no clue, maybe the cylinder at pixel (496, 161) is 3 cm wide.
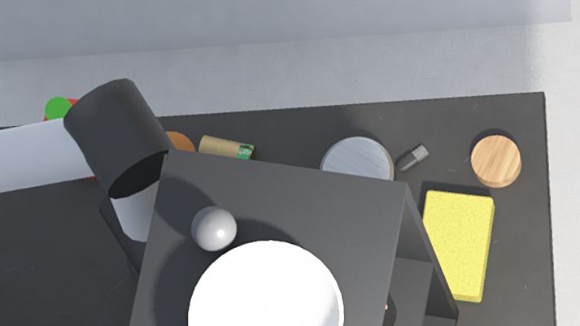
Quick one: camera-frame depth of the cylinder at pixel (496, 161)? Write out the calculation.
Real span ~ 5.5 cm
Edges: (473, 169), (519, 153)
Span in the image = sqrt((519 - 473)**2 + (169 - 153)**2) = 49 px
Focal length ~ 2940 px
Distance = focal length * real span / span in the image = 2940 * 5.5 / 49 = 330.0 cm
